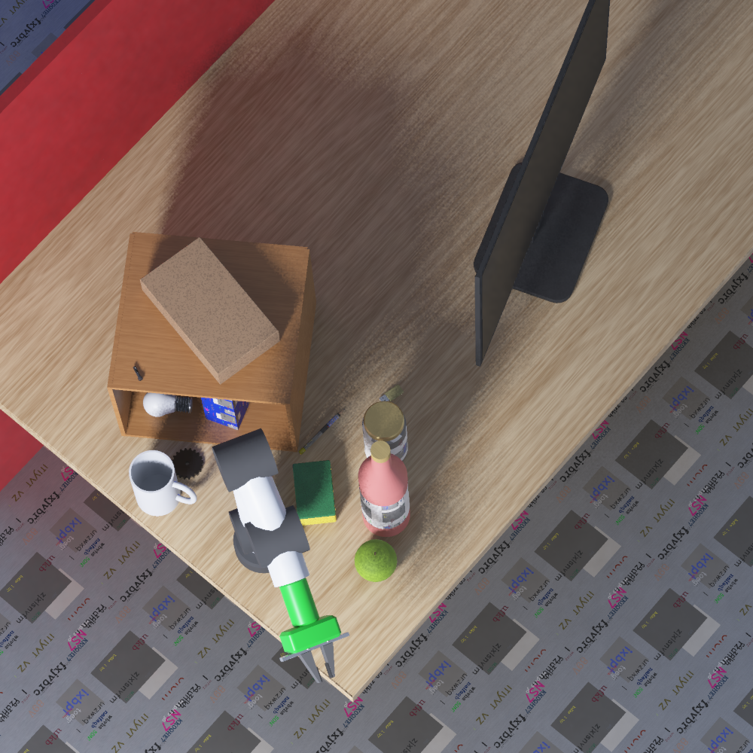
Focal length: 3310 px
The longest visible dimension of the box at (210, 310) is 0.21 m.
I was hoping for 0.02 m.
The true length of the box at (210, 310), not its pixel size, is 0.21 m.
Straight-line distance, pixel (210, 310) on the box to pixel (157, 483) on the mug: 0.34 m.
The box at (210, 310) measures 0.12 m across.
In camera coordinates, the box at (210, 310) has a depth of 5.13 m.
